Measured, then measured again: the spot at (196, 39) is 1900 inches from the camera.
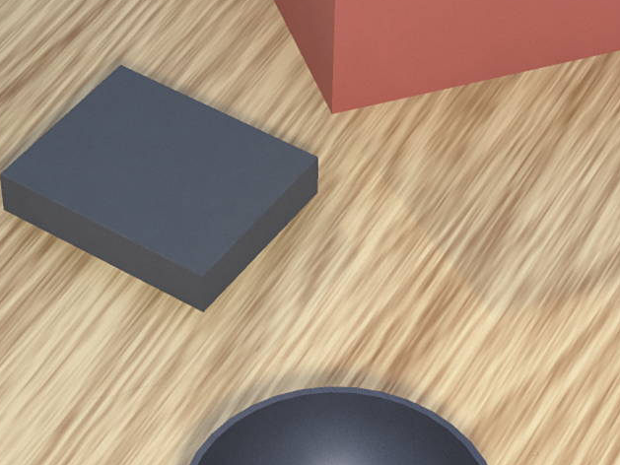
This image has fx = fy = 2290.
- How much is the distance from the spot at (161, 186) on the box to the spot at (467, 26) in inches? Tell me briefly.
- Roughly 6.7 inches in a straight line.
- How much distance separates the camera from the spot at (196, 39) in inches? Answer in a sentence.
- I think there's been a mix-up: it looks like 44.1 inches, not 1900 inches.
